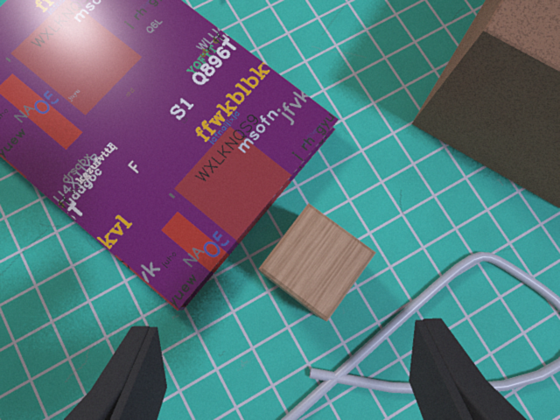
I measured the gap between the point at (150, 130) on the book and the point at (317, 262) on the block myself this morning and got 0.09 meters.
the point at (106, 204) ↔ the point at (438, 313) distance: 0.14 meters
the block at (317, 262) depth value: 0.16 meters
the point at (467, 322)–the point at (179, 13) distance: 0.18 meters
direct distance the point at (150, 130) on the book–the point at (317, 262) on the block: 0.09 meters
